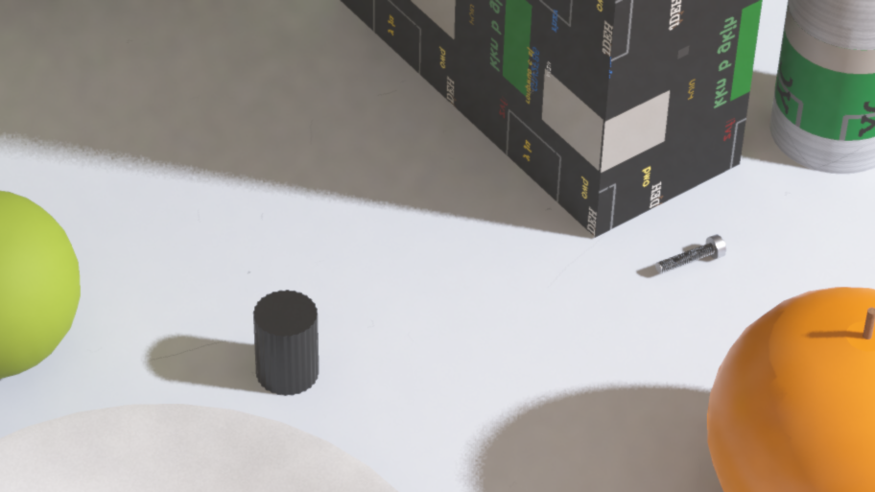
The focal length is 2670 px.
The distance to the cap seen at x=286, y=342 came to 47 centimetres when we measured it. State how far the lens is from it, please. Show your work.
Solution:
Distance = 47.0 cm (from the question)
So the depth is 47.0 cm.
